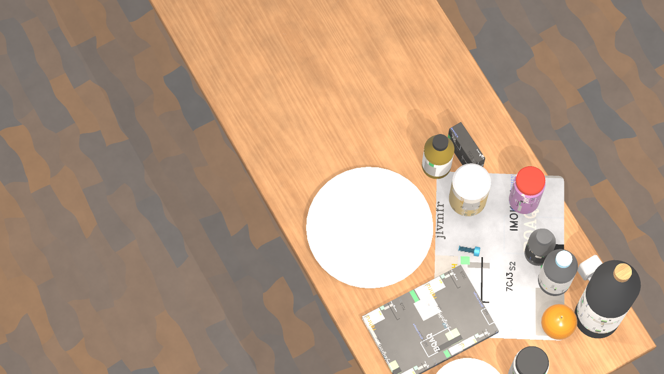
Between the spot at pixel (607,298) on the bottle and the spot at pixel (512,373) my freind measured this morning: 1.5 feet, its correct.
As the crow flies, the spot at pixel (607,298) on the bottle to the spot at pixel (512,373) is 1.5 feet.
